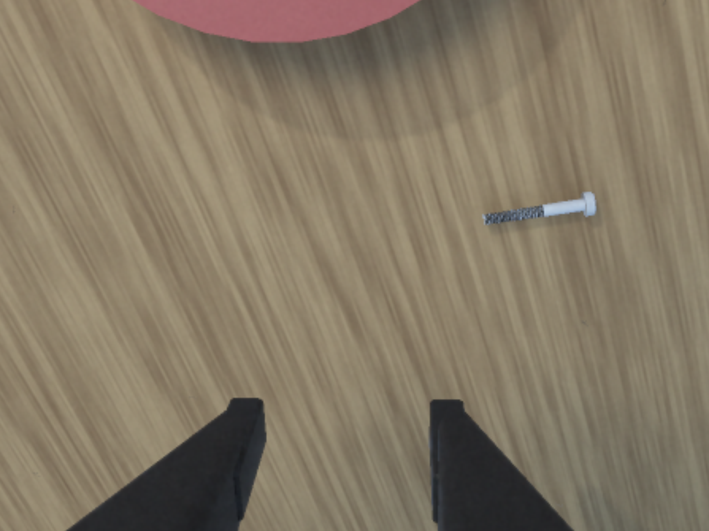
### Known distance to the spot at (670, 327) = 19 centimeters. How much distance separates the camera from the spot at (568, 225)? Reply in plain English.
The range from the camera to the spot at (568, 225) is 18.1 centimeters.

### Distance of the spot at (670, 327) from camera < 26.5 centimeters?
yes

